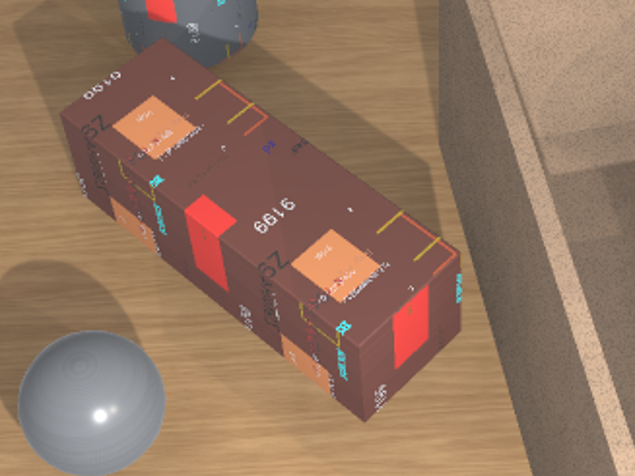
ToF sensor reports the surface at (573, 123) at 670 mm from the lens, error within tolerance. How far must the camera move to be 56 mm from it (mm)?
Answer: That would be 614 mm.
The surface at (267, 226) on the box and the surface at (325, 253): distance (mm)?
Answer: I get 25 mm.
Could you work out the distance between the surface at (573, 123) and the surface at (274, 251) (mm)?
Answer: I get 161 mm.
